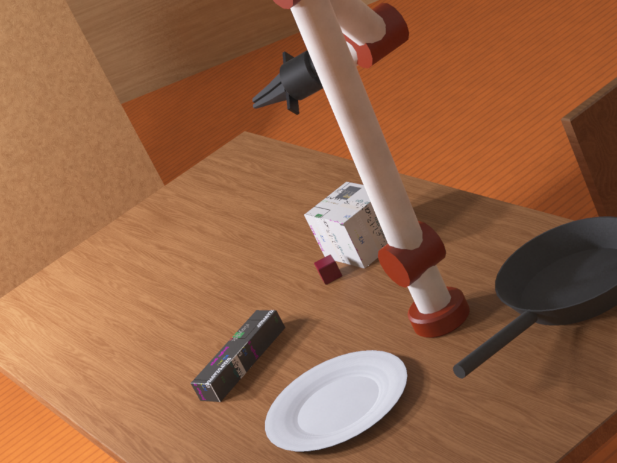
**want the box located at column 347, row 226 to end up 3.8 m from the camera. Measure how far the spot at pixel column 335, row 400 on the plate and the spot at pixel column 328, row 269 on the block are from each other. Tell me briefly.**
Straight line: 0.38 m.

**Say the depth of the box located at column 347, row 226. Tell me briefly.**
It's 2.61 m away.

